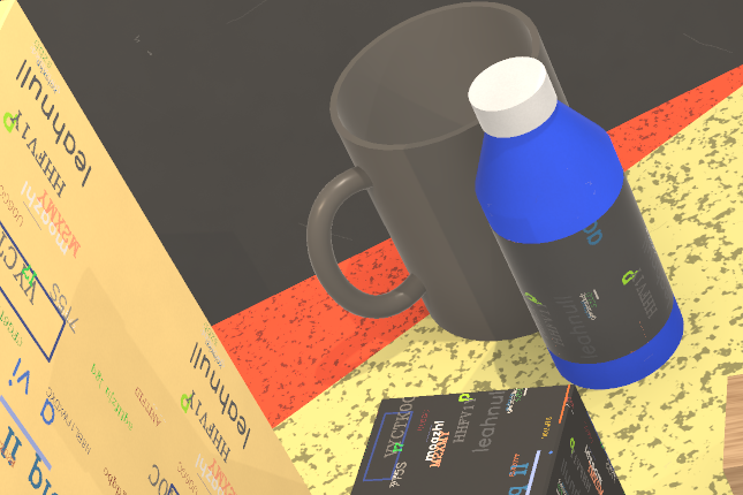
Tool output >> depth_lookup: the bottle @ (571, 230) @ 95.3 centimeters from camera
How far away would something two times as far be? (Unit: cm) 190.6 centimeters
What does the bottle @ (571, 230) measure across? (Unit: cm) 6 centimeters
